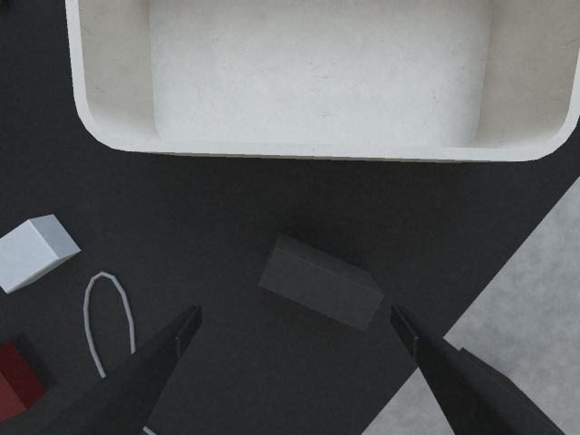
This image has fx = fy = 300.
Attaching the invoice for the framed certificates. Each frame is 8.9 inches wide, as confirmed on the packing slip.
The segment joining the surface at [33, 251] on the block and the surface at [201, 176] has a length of 5 inches.
